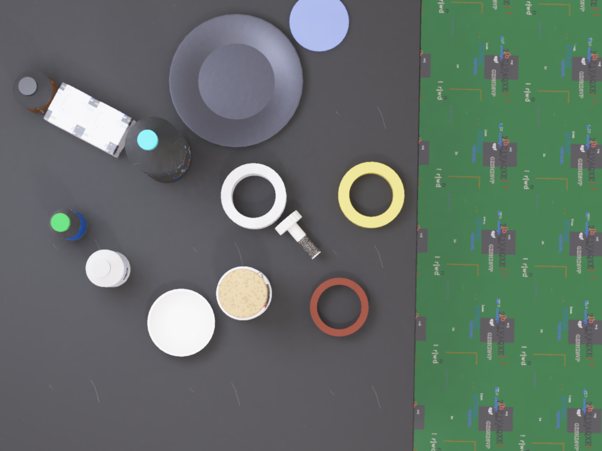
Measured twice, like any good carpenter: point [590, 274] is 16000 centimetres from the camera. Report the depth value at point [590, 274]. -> 16000 centimetres can't be right. It looks like about 355 centimetres.
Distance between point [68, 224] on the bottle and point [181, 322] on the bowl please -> Approximately 27 centimetres
